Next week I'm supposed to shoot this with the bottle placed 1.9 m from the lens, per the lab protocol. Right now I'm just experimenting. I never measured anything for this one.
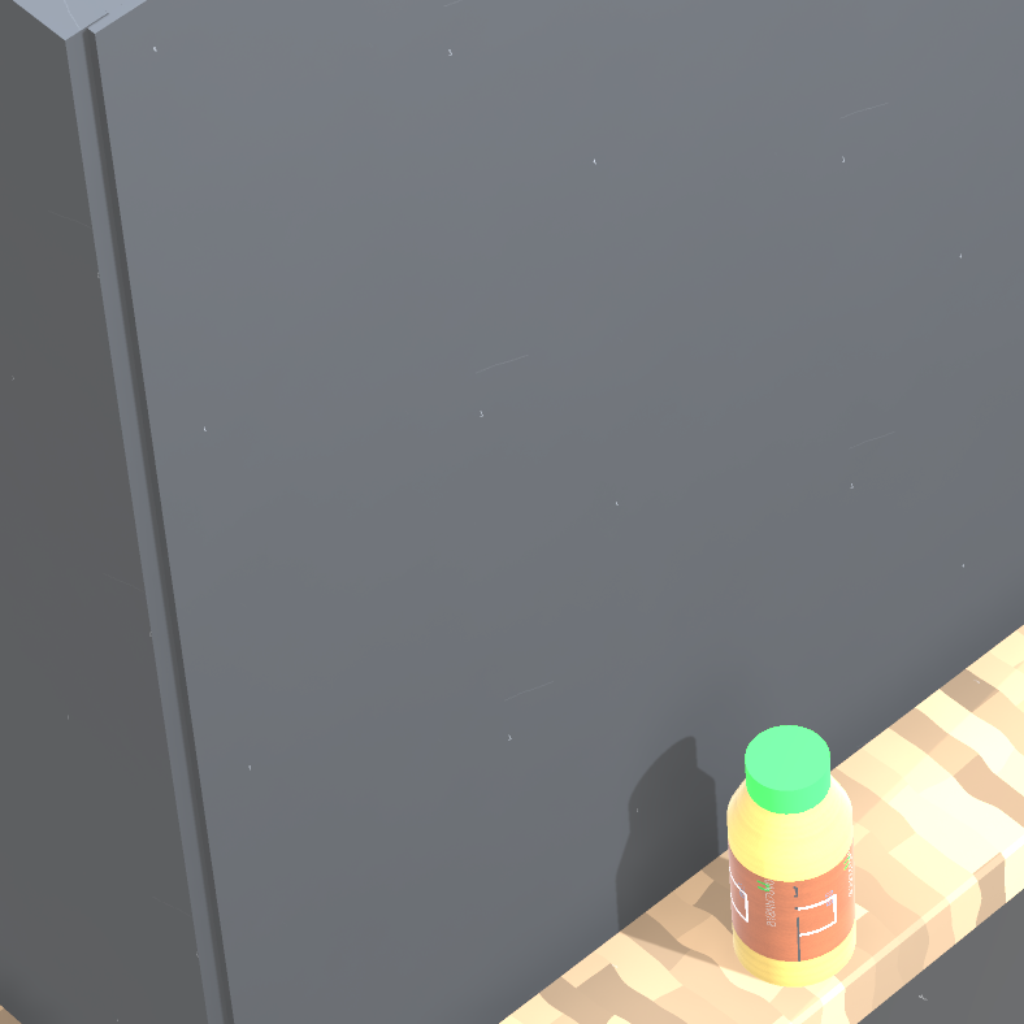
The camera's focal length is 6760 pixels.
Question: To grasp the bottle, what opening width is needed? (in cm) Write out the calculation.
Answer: Depth ≈ 239.6 cm
Edge pixels: (729, 858), (853, 853)
Span in pixels = √((853 − 729)² + (858 − 853)²) = 124 px
Actual span = depth × span in pixels ÷ focal length = 239.6 × 124 ÷ 6760 = 4.4 cm
